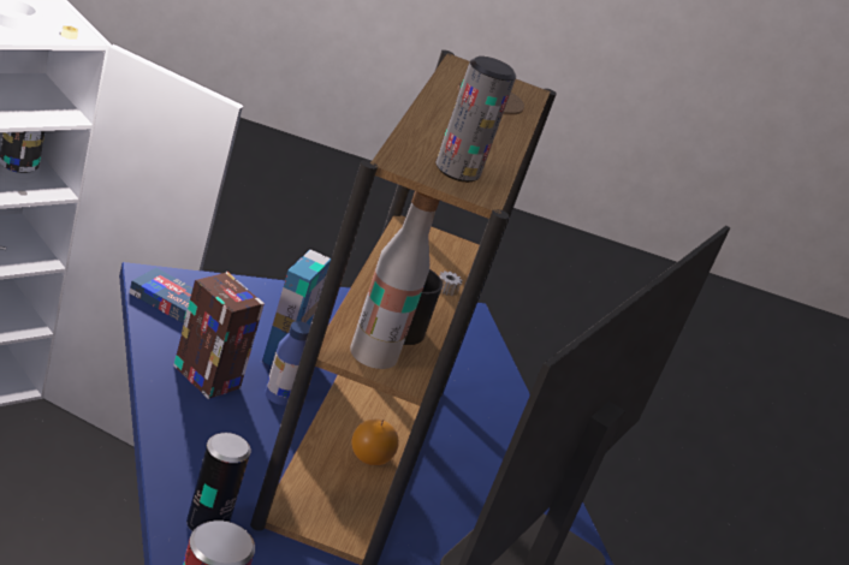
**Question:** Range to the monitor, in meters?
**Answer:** 1.57 meters

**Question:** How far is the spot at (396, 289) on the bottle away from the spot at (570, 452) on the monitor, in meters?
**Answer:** 0.32 meters

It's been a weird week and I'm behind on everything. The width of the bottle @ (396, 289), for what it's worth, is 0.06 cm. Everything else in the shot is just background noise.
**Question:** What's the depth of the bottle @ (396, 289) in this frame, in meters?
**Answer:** 1.45 meters

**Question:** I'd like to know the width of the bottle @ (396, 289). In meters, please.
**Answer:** Roughly 0.06 meters. The 0.06 cm figure must have the wrong number or unit.

